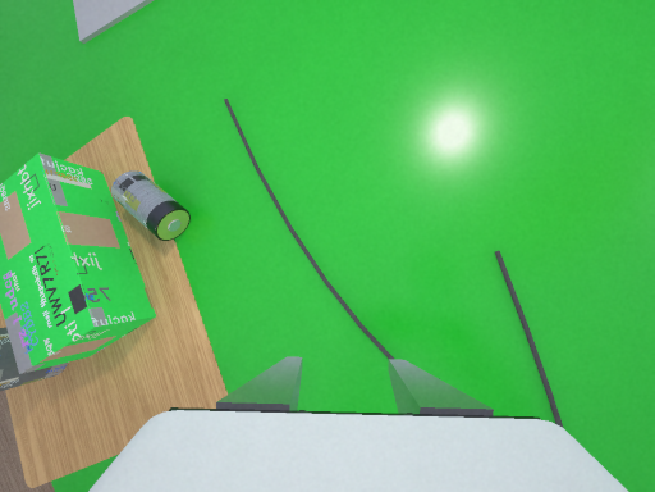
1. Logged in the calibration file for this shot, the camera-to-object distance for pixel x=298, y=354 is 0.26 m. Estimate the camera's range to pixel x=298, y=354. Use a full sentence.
Measured from the camera, pixel x=298, y=354 is 0.26 m away.
